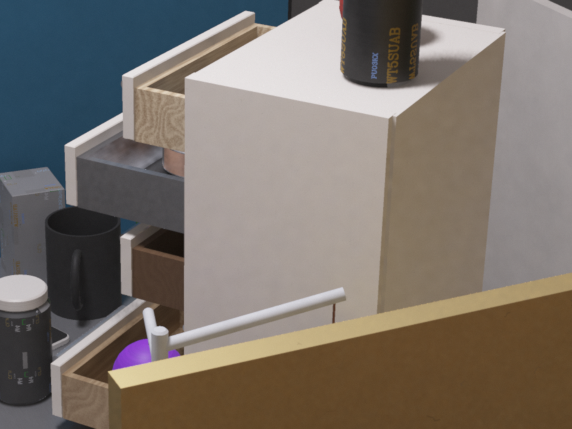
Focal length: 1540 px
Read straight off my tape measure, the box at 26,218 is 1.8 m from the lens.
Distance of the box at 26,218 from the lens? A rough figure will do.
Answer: 1.8 m.
